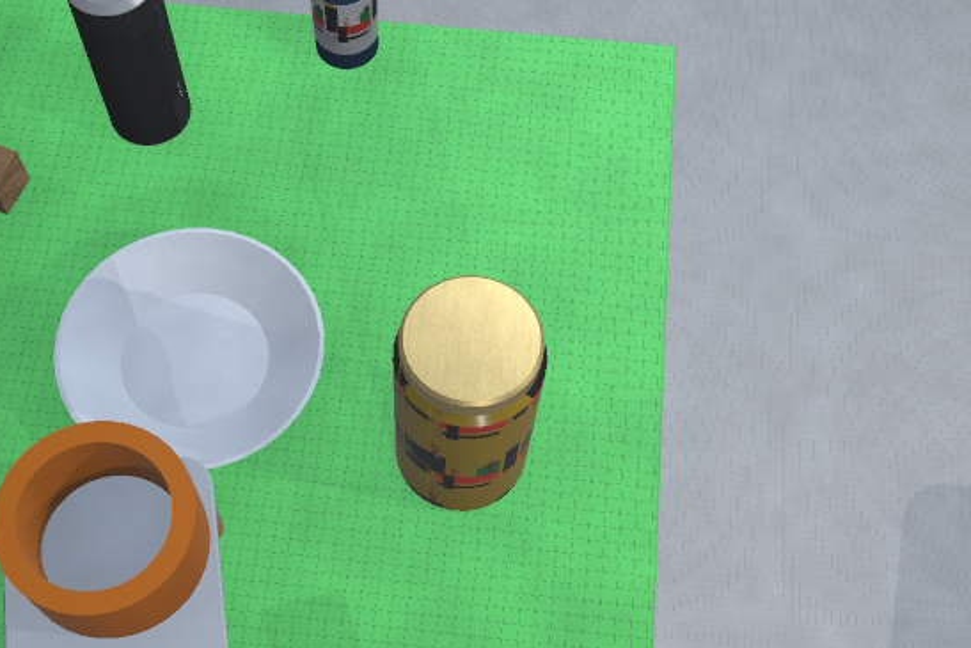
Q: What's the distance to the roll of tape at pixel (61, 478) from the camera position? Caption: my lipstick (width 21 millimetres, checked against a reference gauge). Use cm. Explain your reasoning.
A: Real size: about 9.7 cm
Edges: (7, 577), (192, 485)
Size in the image = sqrt((192 - 7)^2 + (577 - 485)^2) = 207 px
Focal length: about 1290 px
Distance from the camera = focal length * real size / size in the image = 1290 * 9.7 / 207 = 60.4 cm
